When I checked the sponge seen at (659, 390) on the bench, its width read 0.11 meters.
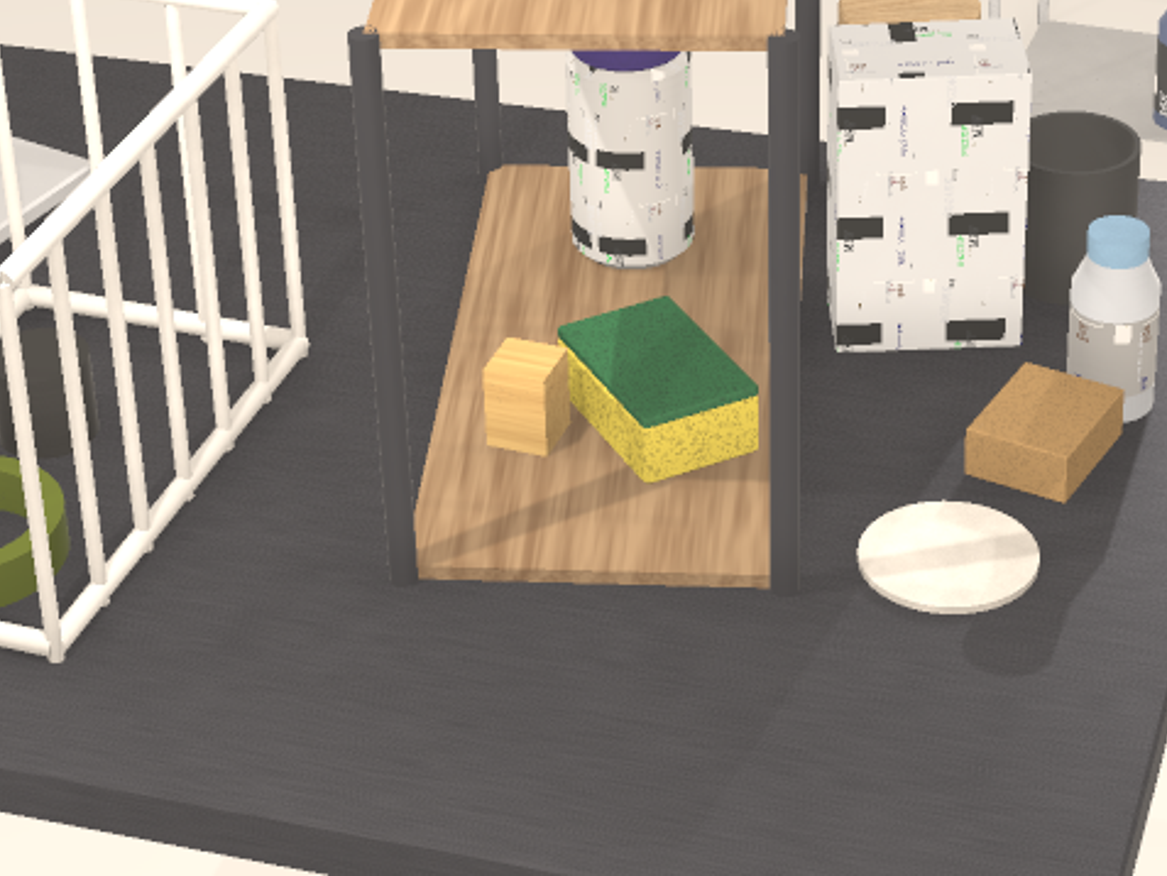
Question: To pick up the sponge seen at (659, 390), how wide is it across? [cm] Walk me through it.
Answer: Real size ≈ 11.0 cm (from the question)
There's nothing to calculate: the width is 11.0 cm.
